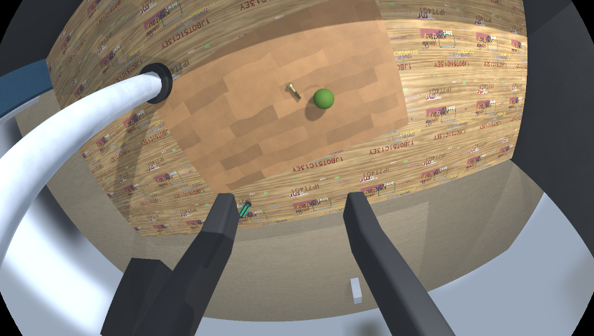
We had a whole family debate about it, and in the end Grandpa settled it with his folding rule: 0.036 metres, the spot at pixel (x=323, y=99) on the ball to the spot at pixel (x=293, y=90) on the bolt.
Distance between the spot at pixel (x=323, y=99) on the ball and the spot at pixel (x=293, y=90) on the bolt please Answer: 0.036 metres
